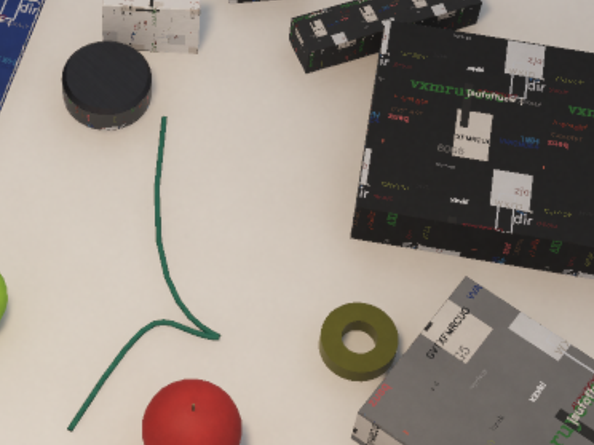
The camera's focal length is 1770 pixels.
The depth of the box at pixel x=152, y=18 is 5.5 feet.
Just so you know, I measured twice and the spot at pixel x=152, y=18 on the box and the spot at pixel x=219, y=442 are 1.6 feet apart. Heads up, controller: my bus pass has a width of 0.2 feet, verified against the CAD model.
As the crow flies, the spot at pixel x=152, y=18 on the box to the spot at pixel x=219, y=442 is 1.6 feet.
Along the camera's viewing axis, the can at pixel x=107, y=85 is 6 feet out.
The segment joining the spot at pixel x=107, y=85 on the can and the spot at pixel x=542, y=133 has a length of 1.5 feet.
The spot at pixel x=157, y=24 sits 6.1 feet from the camera.
